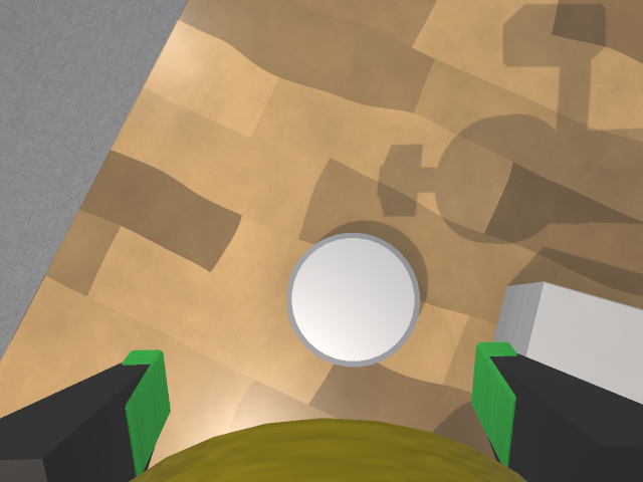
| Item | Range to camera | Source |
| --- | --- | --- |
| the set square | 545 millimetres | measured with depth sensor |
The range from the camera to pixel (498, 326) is 323 millimetres.
